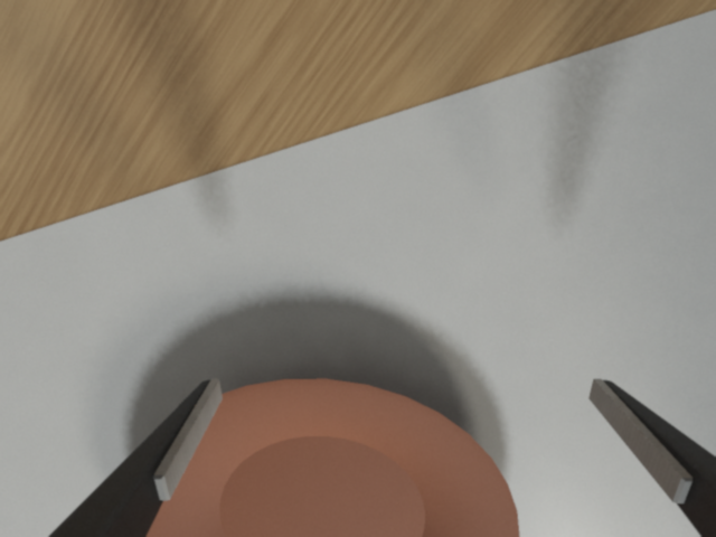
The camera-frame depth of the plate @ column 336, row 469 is 0.15 metres.
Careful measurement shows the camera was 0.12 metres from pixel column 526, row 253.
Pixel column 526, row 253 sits 0.12 metres from the camera.
